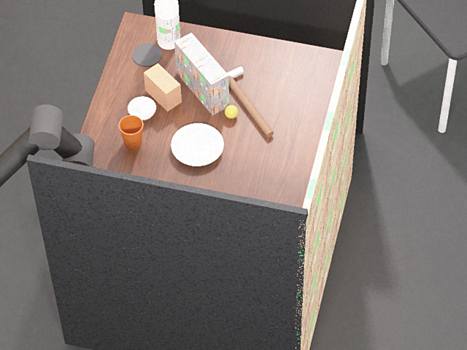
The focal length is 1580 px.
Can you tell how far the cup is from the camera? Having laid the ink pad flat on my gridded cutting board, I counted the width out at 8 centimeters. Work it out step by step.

Actual span ≈ 6.5 cm
Edge pixels: (120, 132), (141, 132)
Span in pixels = 141 - 120 = 21 px
Depth = focal length · actual span / span in pixels = 1580 · 6.5 / 21 = 489.0 cm
